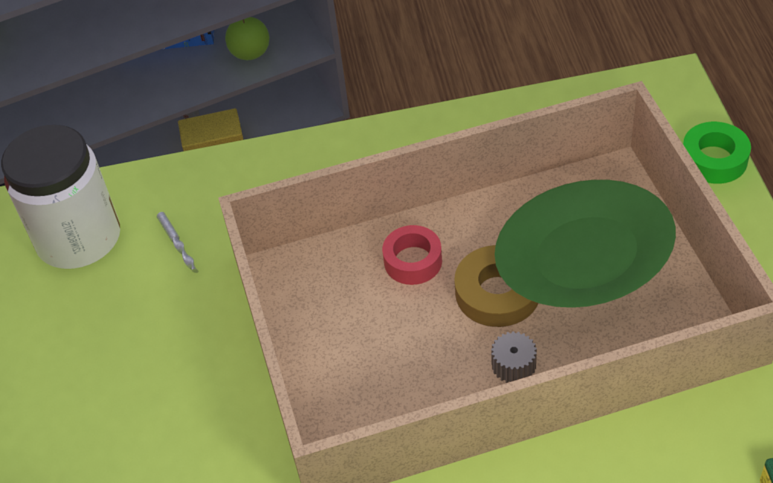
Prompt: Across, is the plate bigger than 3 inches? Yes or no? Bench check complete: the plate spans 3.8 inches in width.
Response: Yes

